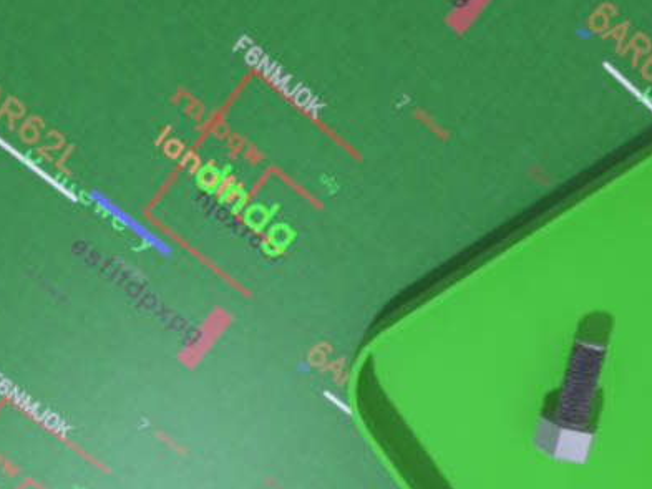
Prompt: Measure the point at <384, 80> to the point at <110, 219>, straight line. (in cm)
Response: 17.6 centimeters.

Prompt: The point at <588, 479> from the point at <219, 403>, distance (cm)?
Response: 23.3 centimeters.

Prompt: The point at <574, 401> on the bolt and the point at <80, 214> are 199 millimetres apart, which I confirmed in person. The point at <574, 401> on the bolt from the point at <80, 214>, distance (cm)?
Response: 19.9 centimeters.

